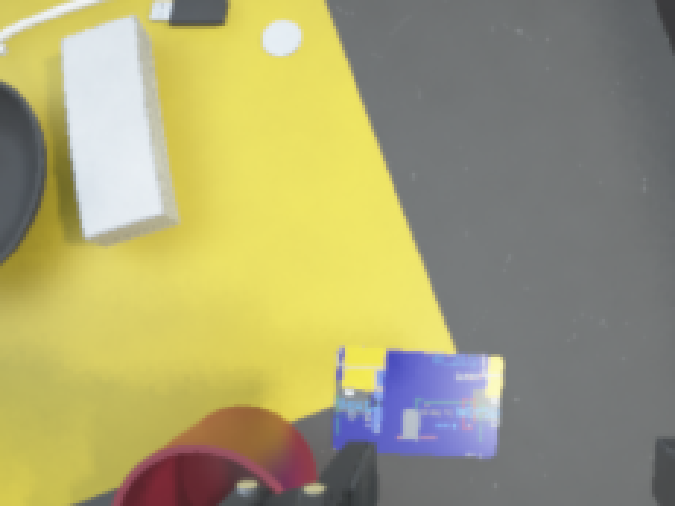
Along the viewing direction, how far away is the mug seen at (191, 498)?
around 302 millimetres
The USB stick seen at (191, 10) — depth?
around 329 millimetres
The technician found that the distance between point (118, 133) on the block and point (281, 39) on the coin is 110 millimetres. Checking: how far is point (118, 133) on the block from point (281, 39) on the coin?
110 millimetres
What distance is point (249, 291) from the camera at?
around 341 millimetres
